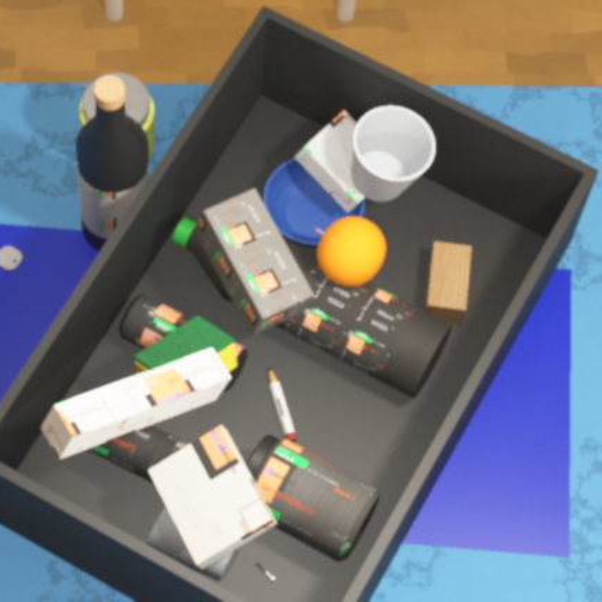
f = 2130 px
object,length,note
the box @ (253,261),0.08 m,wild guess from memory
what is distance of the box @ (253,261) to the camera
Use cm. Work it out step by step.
Physical size ≈ 13.7 cm
Endpoints: (222, 203), (285, 319)
Size in the image = √((285 - 222)² + (319 - 203)²) = 132 px
Distance = focal length · physical size / size in the image = 2130 · 13.7 / 132 = 221.1 cm
